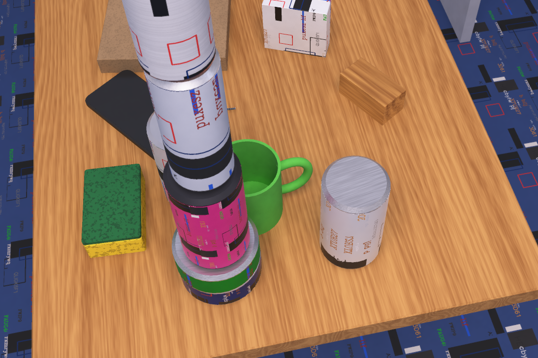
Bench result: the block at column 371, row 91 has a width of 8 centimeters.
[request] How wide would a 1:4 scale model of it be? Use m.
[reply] 0.02 meters
